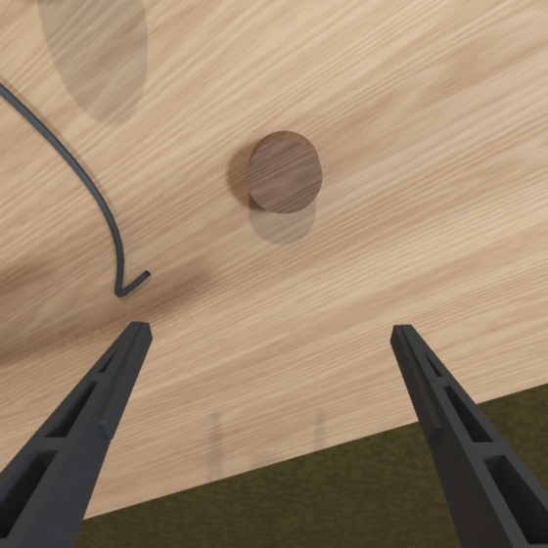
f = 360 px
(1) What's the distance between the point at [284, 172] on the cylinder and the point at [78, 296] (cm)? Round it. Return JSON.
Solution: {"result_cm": 21}
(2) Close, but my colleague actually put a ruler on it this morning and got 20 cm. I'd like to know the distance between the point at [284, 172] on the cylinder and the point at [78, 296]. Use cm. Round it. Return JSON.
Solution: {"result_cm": 20}
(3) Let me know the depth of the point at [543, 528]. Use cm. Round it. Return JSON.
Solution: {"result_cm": 7}
